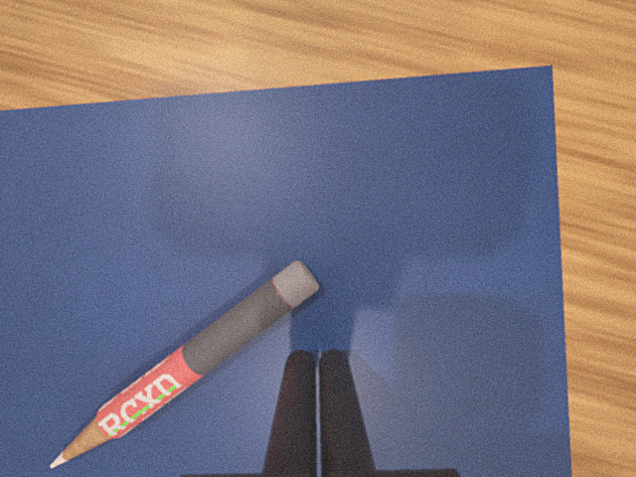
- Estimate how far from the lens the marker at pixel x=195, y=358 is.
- roughly 4.8 inches
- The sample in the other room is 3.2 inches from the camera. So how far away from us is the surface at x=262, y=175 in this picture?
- roughly 5.2 inches
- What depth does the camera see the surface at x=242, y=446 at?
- roughly 5.4 inches
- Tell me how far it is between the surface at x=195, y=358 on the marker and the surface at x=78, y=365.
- roughly 2.2 inches
